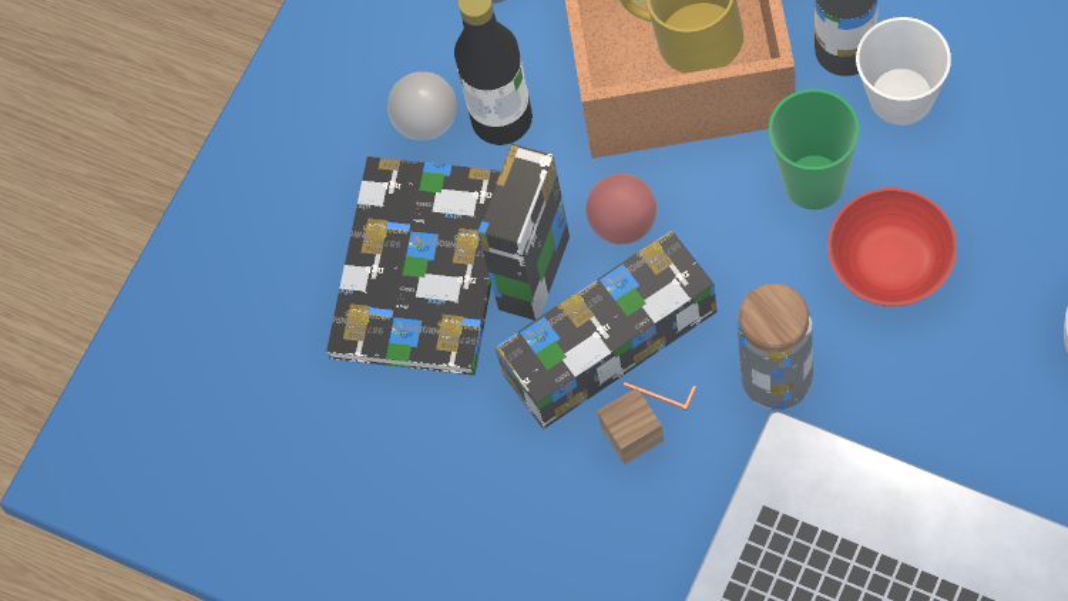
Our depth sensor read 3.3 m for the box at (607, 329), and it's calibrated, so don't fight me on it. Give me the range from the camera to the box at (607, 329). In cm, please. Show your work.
Distance = 330.0 cm (your figure)
No estimate is needed, so the answer is 330.0 cm.
